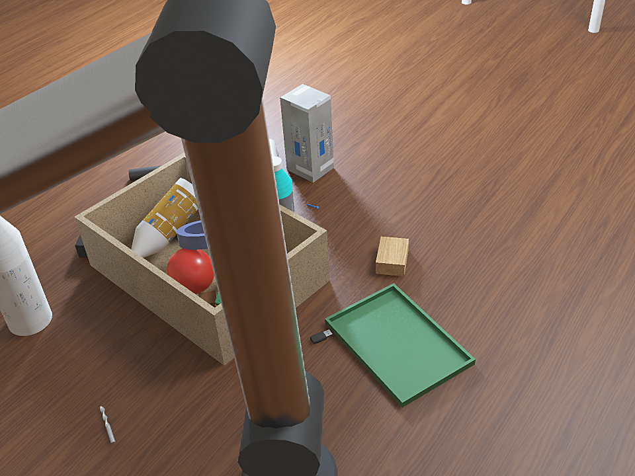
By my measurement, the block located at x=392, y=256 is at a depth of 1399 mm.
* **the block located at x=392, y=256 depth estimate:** 1399 mm
